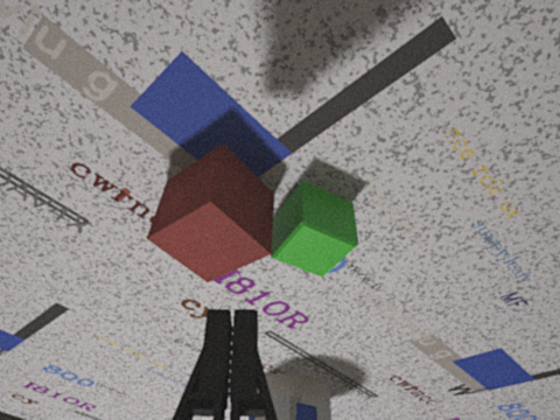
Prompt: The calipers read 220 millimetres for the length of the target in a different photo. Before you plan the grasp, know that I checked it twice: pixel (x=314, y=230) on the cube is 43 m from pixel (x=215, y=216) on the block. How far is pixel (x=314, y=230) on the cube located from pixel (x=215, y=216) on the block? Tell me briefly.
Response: It looks closer to 43 millimetres, so I'd double-check that 43 m.

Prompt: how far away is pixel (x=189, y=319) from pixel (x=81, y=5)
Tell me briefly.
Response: It comes to 207 millimetres.

